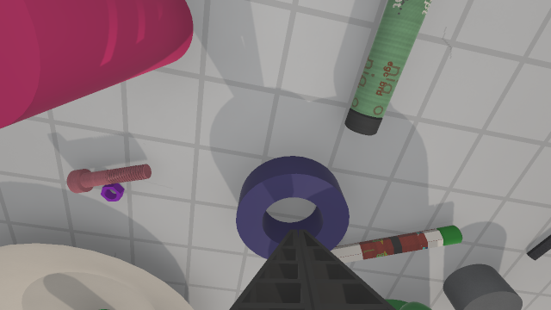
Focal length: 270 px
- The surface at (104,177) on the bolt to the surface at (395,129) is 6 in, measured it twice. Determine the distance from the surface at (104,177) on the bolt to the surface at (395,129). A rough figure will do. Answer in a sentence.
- A string stretched from the surface at (104,177) on the bolt to the surface at (395,129) would measure 6 in.
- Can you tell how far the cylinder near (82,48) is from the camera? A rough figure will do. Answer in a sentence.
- The camera is separated from the cylinder near (82,48) by 2 in.
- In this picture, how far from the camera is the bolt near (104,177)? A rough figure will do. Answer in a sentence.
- The depth at the bolt near (104,177) is 5 in.
